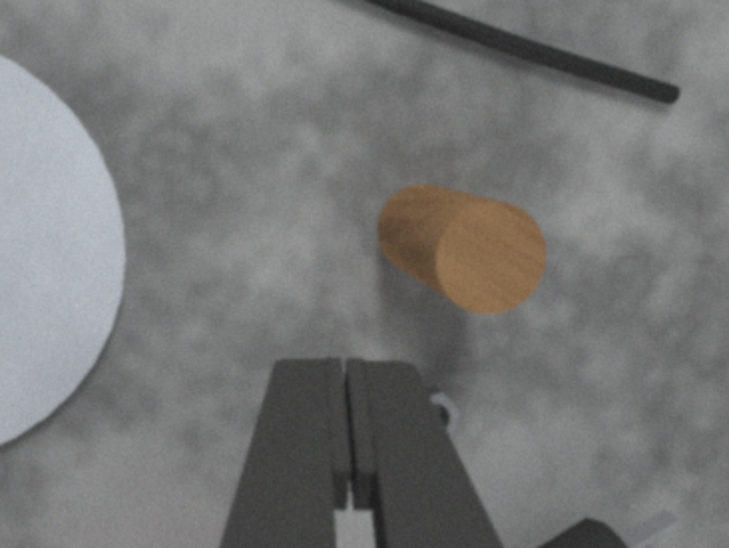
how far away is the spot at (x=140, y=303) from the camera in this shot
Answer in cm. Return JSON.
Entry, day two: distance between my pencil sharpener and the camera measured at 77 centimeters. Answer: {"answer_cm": 19.7}
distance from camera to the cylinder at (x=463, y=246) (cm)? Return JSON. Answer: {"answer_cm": 16.5}
